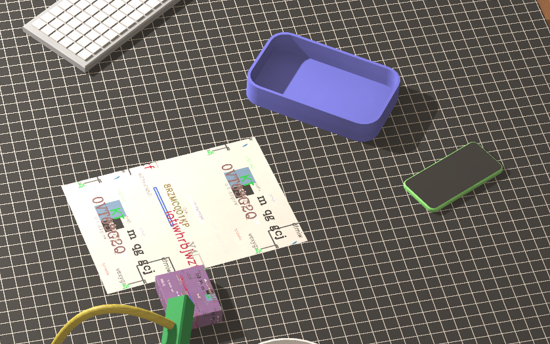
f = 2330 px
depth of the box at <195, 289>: 319 centimeters
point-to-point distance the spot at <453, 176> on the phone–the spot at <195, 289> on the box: 44 centimeters
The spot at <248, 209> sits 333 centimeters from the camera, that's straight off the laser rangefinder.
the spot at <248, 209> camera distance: 333 centimeters
